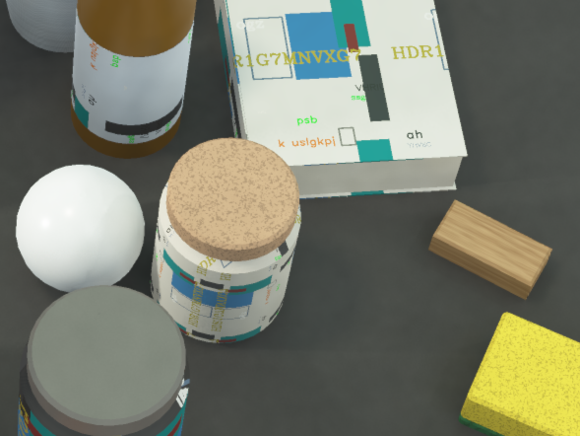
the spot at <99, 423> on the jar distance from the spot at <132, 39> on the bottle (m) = 0.242
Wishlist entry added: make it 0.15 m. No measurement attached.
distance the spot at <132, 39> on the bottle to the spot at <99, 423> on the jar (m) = 0.242
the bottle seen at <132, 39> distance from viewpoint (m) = 1.145
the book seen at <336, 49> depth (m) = 1.25
